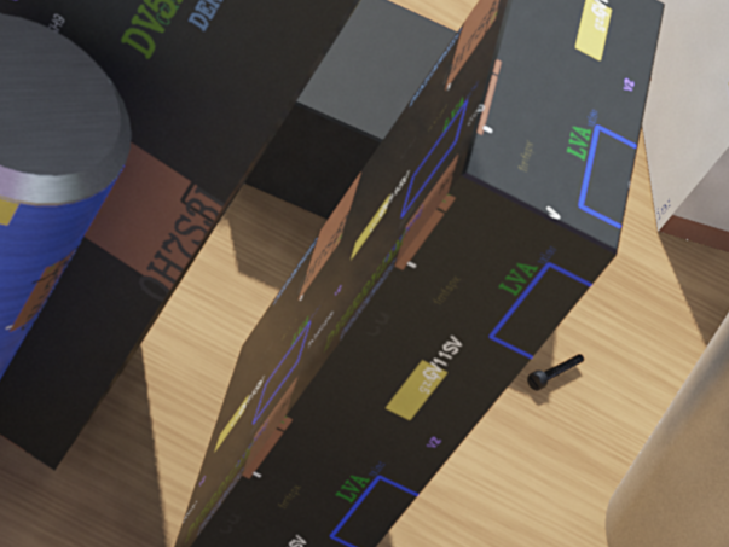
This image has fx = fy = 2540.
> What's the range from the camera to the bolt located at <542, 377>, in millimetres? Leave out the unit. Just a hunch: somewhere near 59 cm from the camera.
747
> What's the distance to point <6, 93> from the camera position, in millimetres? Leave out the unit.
538
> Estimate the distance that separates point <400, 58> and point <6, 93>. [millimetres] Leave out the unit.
236
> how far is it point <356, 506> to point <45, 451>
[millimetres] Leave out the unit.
90
